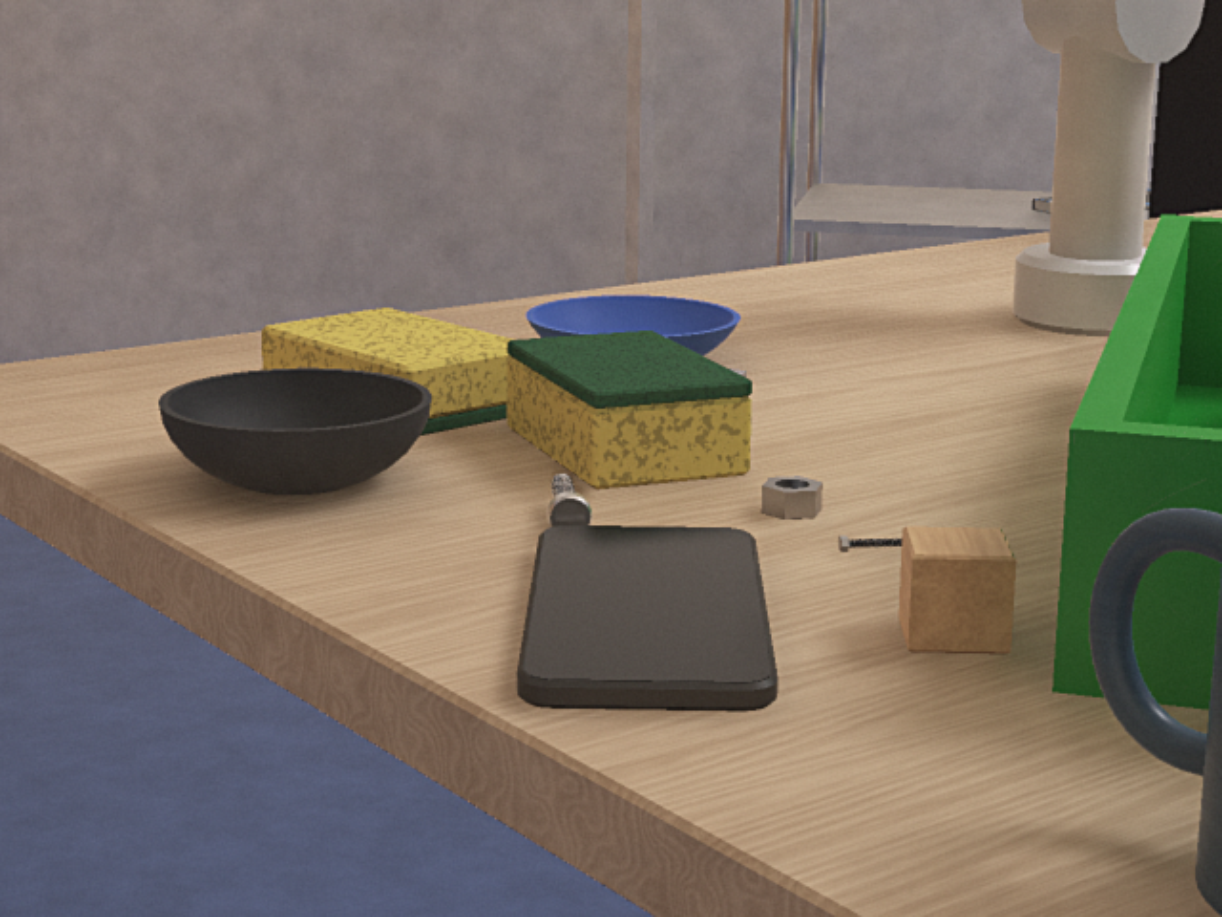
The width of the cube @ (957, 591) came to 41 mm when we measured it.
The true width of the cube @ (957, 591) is 41 mm.
